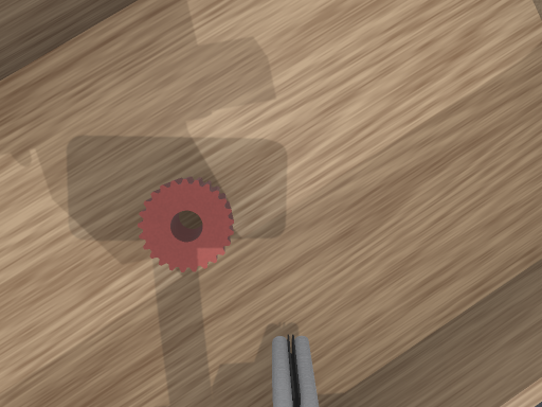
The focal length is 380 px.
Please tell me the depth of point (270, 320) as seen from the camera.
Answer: I'd say 14.6cm.
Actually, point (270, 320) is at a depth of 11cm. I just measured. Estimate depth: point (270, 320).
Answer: 11cm from the camera.
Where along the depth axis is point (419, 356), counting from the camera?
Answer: The camera is 11.2cm from point (419, 356).
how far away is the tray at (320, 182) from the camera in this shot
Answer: That's 10.8cm.
